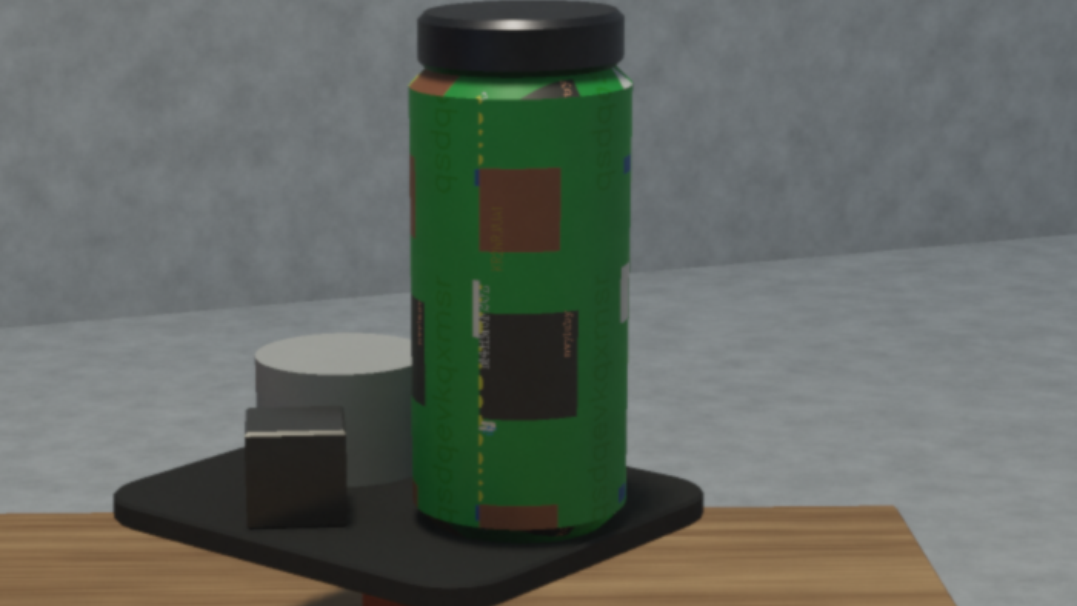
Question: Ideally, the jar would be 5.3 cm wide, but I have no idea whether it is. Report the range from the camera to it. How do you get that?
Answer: Real size ≈ 6.0 cm
Edges: (411, 271), (628, 271)
Apparent size = 628 − 411 = 217 px
Focal length ≈ 2530 px
Distance = focal length × real size / apparent size = 2530 × 6.0 / 217 = 70.0 cm
